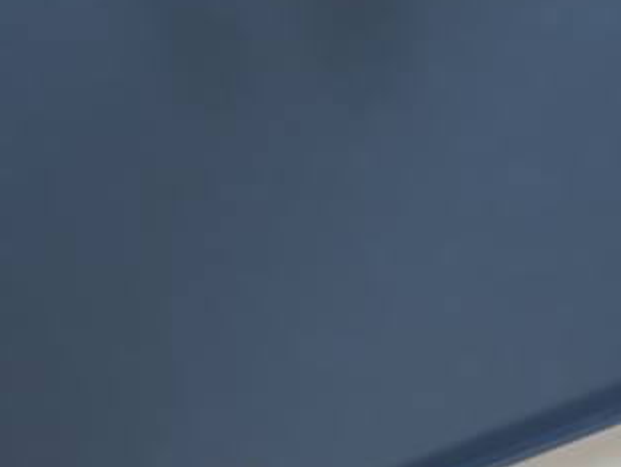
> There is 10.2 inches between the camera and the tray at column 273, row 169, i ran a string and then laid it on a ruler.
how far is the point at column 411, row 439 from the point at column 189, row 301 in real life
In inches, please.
About 3.1 inches.
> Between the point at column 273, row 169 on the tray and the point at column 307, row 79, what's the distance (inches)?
About 1.1 inches.
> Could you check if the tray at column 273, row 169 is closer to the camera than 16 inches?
Yes.
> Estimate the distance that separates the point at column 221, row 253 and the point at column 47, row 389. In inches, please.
About 2.6 inches.
